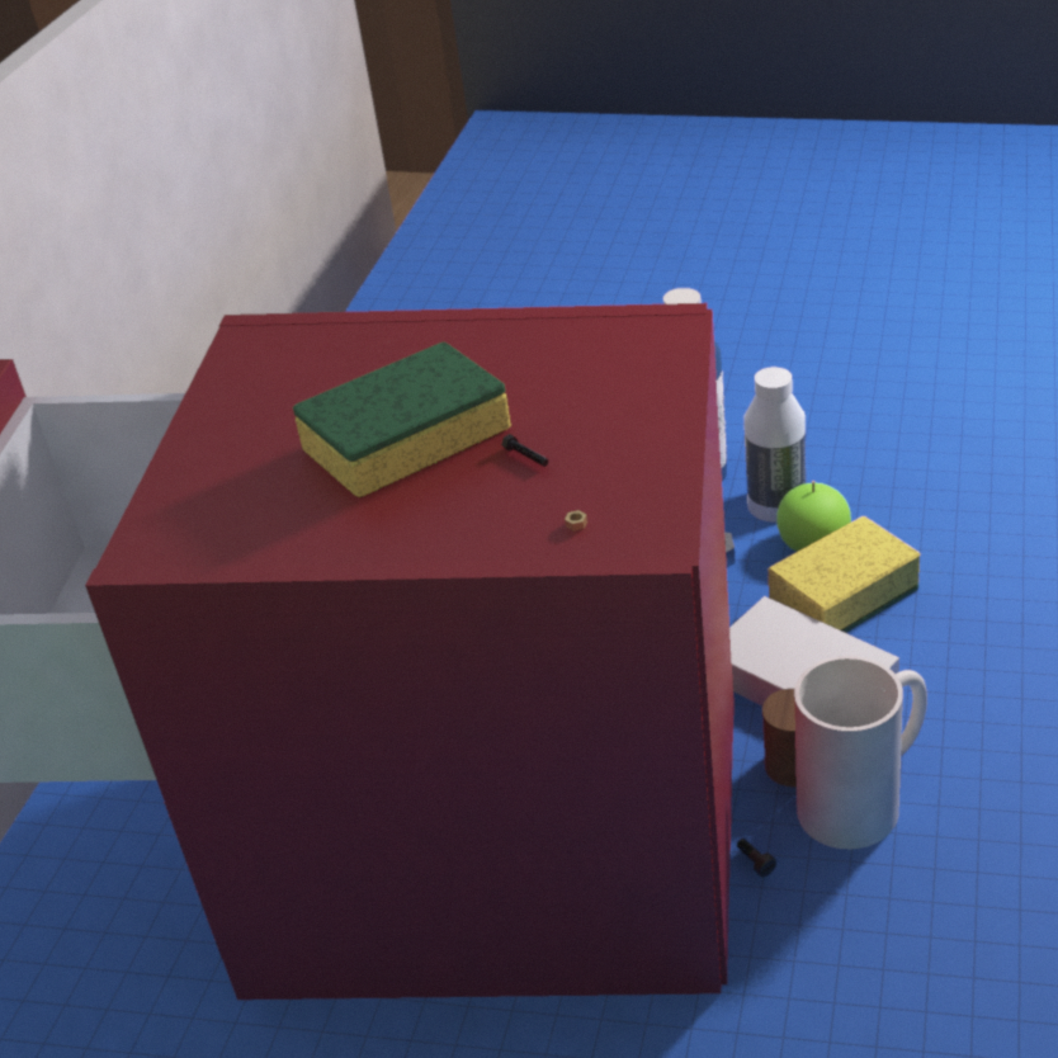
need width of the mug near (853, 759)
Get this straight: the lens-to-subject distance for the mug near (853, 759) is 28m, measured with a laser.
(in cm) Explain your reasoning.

28m can't be right, so I'll go by the picture.
Distance ≈ 105.4 cm
Edges: (796, 752), (906, 752)
Span in pixels = 906 − 796 = 110 px
Focal length ≈ 1630 px
True span = distance × span in pixels / focal length = 105.4 × 110 / 1630 = 7.1 cm
